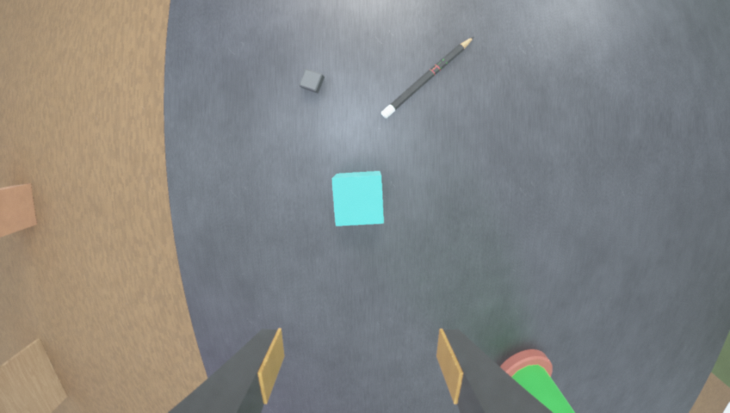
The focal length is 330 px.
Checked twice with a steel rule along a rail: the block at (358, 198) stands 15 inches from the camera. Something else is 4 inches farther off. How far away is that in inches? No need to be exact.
19
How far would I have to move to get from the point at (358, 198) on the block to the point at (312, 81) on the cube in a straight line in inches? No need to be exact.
6
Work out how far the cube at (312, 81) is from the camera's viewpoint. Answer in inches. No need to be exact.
15
